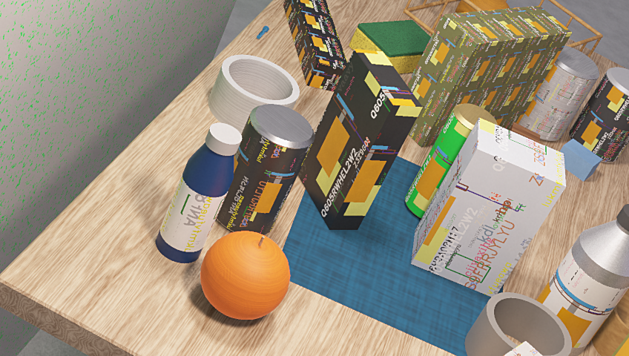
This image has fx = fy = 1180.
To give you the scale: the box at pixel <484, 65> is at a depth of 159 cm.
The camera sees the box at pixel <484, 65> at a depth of 159 cm.
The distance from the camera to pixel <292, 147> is 126 cm.
